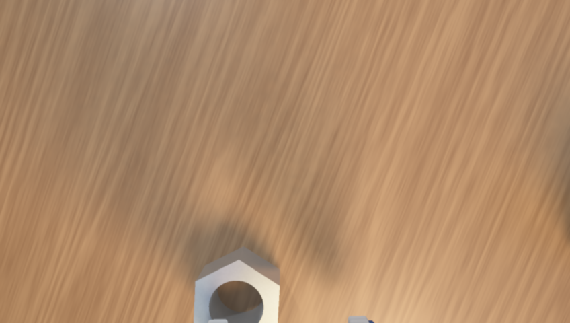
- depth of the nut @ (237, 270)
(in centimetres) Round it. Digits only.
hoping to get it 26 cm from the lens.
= 13
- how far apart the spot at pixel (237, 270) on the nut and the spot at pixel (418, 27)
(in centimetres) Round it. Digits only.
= 12
